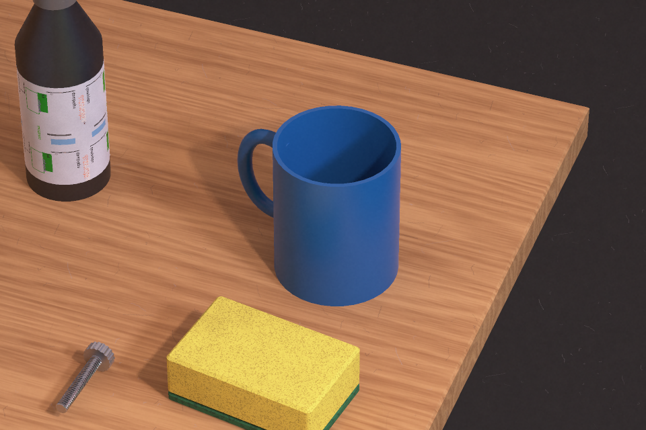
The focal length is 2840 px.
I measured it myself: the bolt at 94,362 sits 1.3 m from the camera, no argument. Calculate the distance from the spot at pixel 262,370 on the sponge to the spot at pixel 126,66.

0.27 m

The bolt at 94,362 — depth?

1.3 m

